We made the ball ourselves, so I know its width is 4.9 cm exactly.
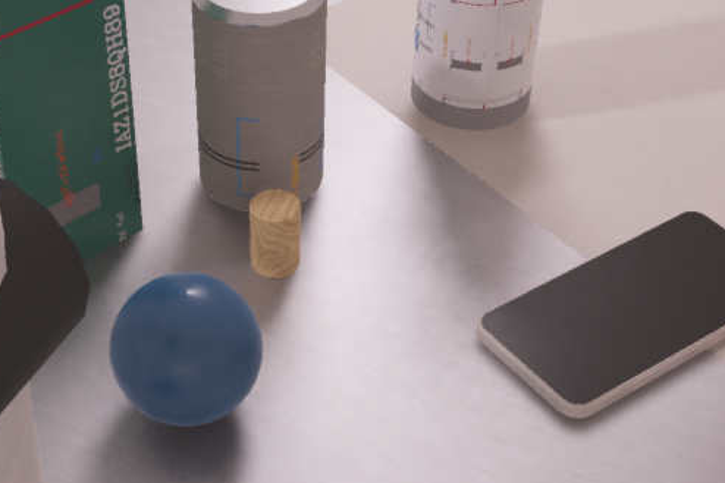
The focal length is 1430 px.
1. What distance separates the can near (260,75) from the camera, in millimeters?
roughly 514 millimetres
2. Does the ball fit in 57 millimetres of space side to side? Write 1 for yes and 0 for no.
1
